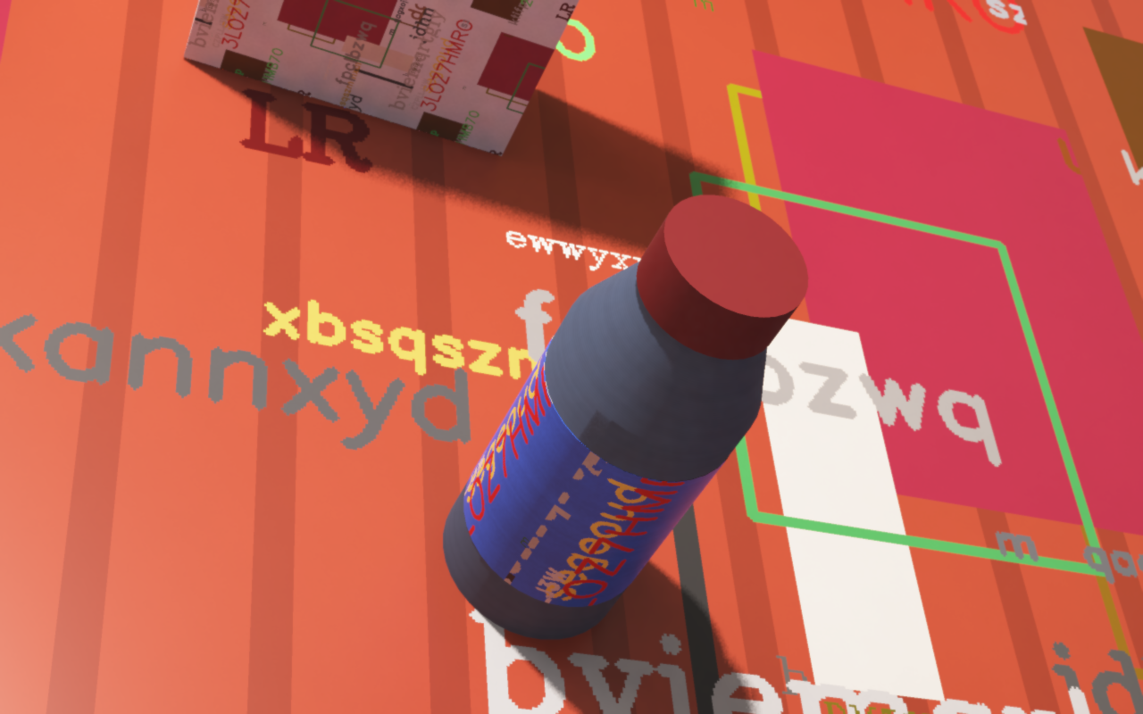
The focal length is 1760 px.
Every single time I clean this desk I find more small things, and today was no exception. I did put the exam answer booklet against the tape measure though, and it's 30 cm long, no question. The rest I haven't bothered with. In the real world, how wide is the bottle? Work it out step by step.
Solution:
Distance from the camera ≈ 35.4 cm
Edges: (543, 354), (710, 479)
Size in the image = √((710 − 543)² + (479 − 354)²) = 209 px
Real size = distance from the camera × size in the image / focal length = 35.4 × 209 / 1760 = 4.2 cm
